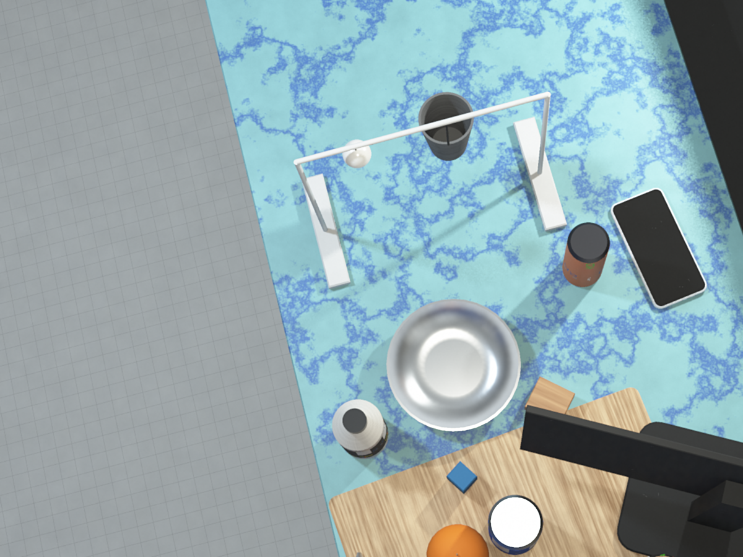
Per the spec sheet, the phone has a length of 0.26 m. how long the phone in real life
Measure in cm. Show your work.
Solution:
Physical span = 26.0 cm, as given
No estimate is needed, so the answer is 26.0 cm.
